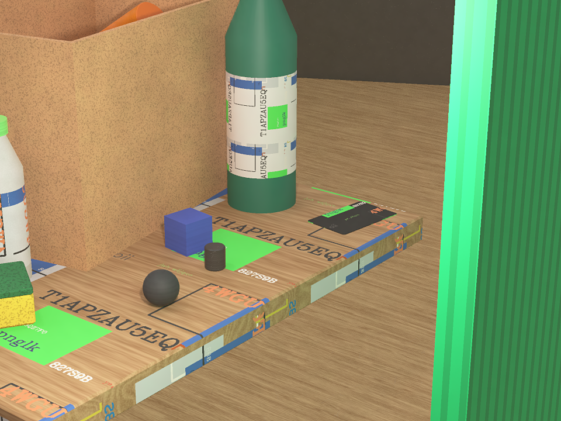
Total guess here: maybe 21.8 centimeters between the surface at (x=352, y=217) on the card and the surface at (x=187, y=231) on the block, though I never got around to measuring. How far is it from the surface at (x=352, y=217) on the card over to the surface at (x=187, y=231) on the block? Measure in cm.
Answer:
Somewhere around 19.8 centimeters.
